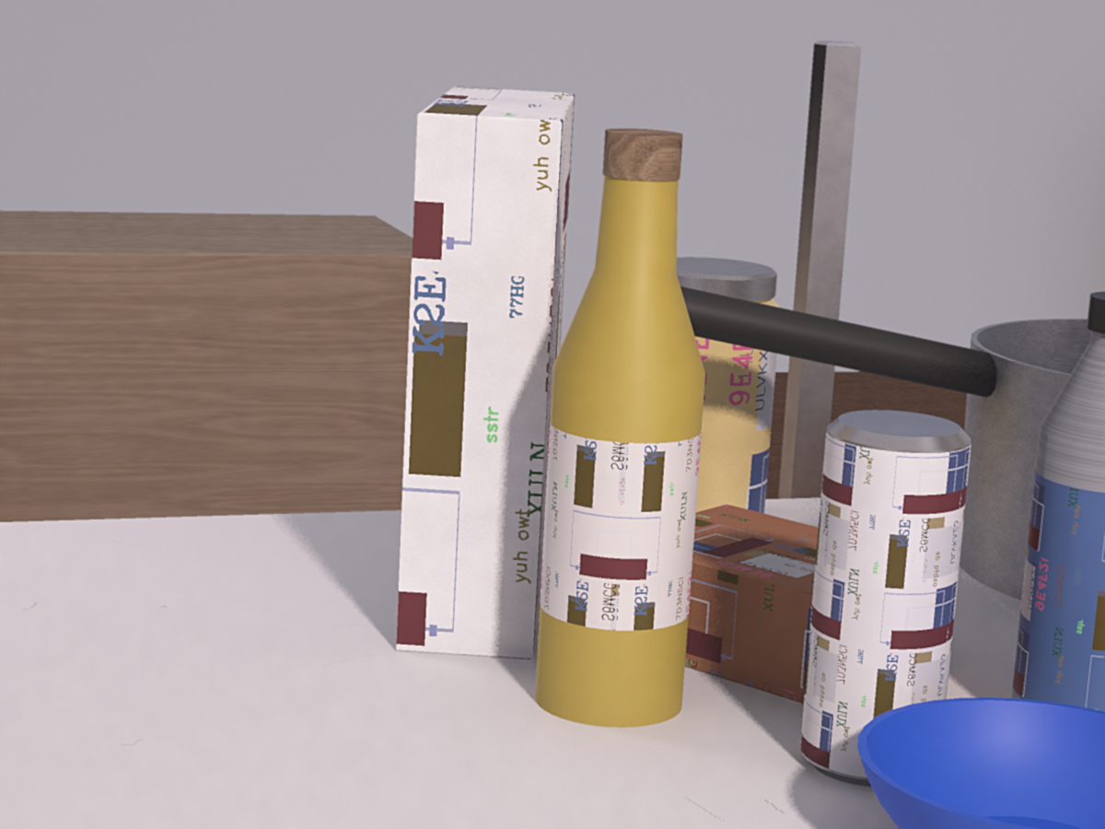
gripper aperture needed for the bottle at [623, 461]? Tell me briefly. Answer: Around 59 millimeters across.
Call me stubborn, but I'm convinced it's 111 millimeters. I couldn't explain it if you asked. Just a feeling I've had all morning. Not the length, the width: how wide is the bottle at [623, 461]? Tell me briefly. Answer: 59 millimeters
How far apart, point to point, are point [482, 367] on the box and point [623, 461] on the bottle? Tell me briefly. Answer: ~99 millimeters
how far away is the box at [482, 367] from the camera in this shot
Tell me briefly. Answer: 911 millimeters or so.
